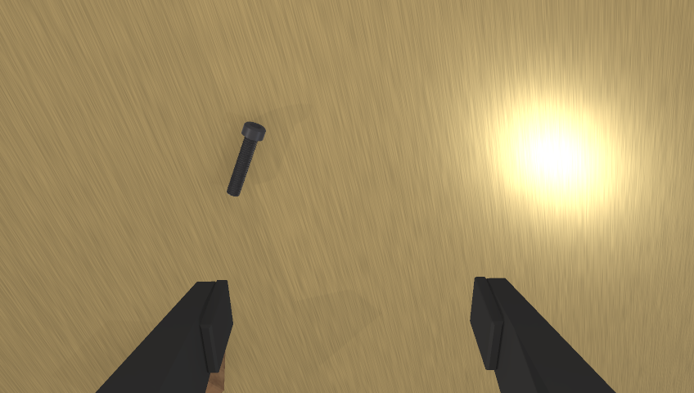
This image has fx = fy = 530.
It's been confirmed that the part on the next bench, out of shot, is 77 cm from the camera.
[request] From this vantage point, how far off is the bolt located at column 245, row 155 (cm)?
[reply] 36.6 cm
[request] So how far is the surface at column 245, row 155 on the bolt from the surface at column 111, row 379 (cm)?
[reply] 29.3 cm
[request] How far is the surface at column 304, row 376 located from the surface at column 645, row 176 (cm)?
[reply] 34.8 cm
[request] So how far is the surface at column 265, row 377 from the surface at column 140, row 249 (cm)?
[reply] 16.9 cm
